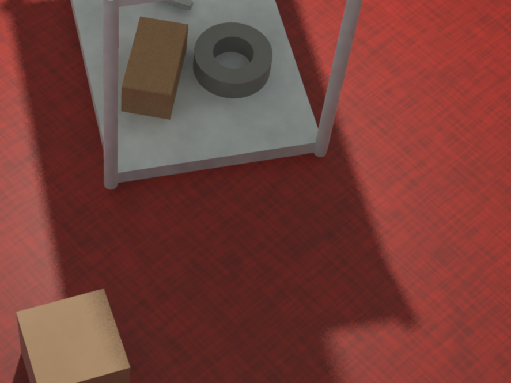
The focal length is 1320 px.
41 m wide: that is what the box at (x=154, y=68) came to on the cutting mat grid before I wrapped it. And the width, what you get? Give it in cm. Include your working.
41 m can't be right, so I'll go by the picture.
Depth ≈ 100.2 cm
Endpoints: (128, 61), (180, 73)
Span in the image = √((180 - 128)² + (73 - 61)²) = 53 px
True span = depth · span in the image / focal length = 100.2 · 53 / 1320 = 4.0 cm
